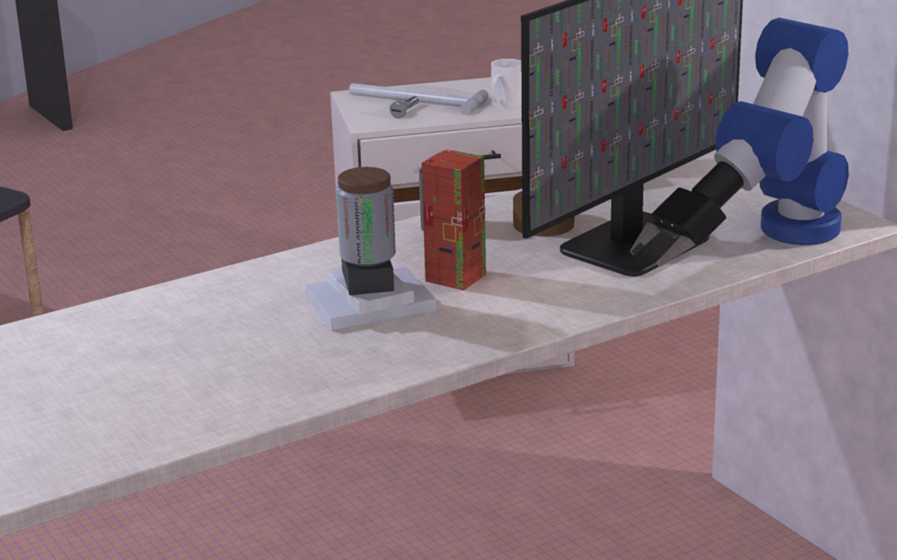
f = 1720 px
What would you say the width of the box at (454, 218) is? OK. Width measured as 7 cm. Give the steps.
Actual size ≈ 7.0 cm (as stated)
Answer: 7.0 cm
